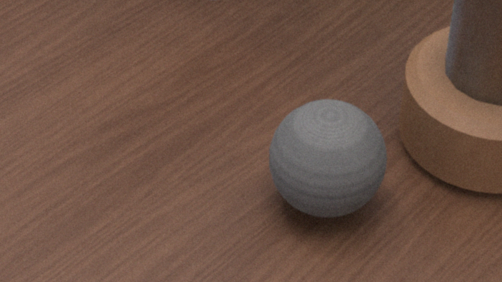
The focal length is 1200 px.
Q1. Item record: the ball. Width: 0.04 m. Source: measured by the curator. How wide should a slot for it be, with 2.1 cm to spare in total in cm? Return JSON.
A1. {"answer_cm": 6.1}

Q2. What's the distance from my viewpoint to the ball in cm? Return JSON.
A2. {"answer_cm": 39.9}

